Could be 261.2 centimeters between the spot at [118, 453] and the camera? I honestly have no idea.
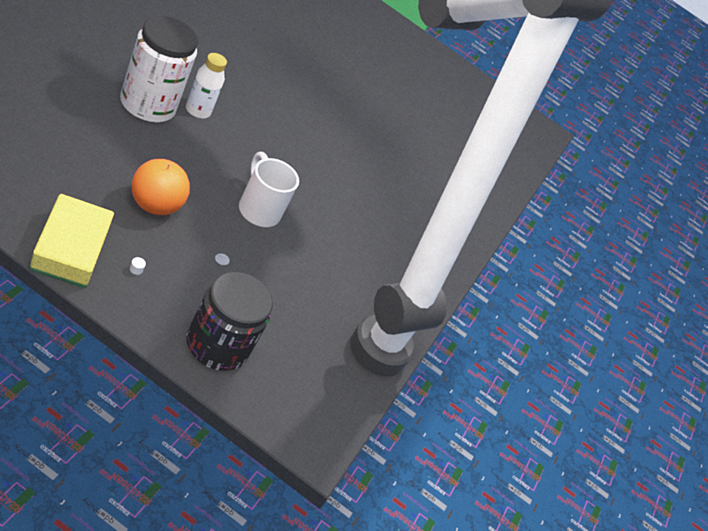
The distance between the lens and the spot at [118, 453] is 207.1 centimeters.
